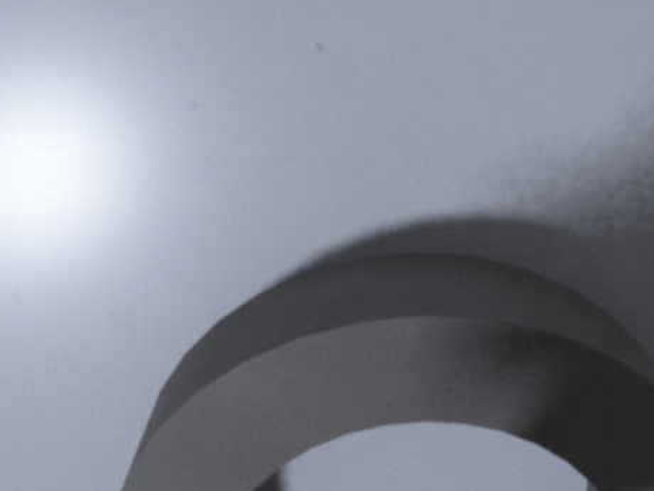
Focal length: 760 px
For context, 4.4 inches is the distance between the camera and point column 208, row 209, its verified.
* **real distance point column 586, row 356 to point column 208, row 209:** 2.2 inches
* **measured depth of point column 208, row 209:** 4.4 inches
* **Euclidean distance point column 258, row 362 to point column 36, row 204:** 1.6 inches
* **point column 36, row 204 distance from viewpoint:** 4.4 inches
